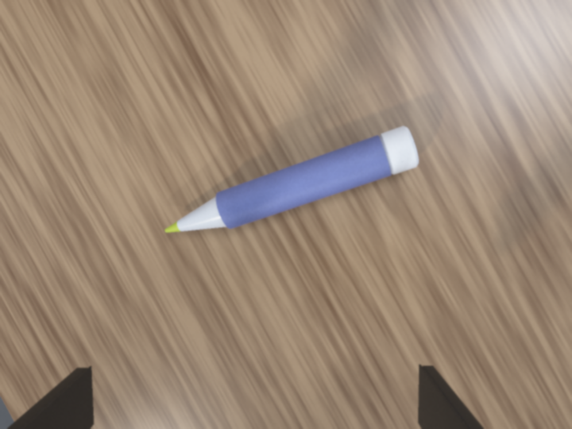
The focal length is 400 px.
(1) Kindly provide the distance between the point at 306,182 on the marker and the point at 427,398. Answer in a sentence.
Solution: That's roughly 7.8 cm.
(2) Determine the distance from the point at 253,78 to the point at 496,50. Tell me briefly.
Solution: 9.1 cm
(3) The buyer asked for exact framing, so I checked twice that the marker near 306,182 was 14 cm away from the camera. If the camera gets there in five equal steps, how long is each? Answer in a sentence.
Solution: Going by the figure you gave, it's 2.8 cm.
